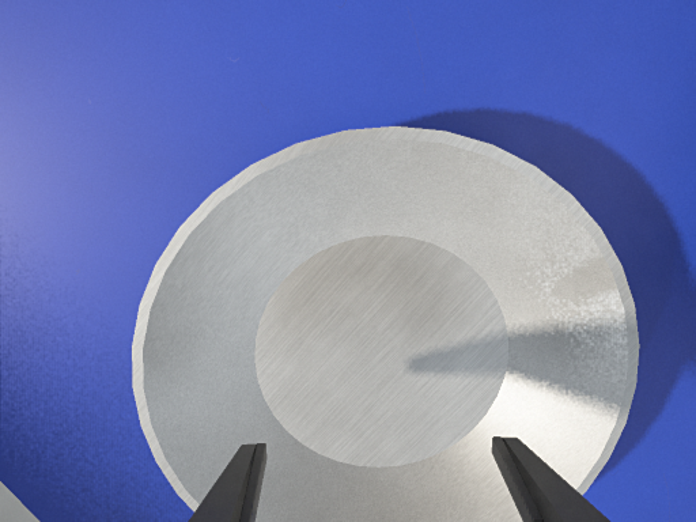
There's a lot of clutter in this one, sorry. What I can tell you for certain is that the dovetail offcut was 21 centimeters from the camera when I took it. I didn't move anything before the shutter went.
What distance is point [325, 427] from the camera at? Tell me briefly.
Somewhere near 17.6 centimeters.

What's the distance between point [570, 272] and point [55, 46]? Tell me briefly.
15.5 centimeters

